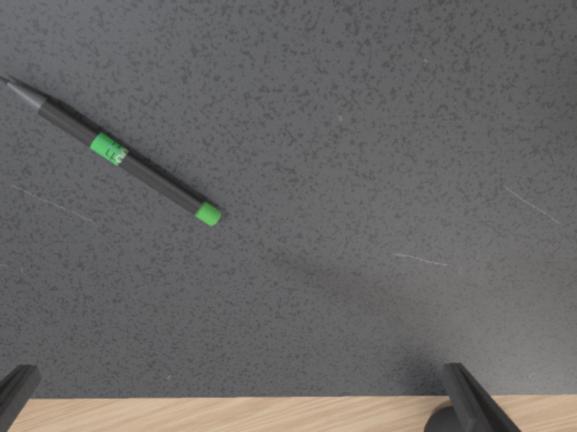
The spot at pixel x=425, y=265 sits 8 in from the camera.
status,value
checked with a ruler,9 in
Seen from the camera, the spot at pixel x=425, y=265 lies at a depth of 9 in.
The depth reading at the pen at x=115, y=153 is 7 in.
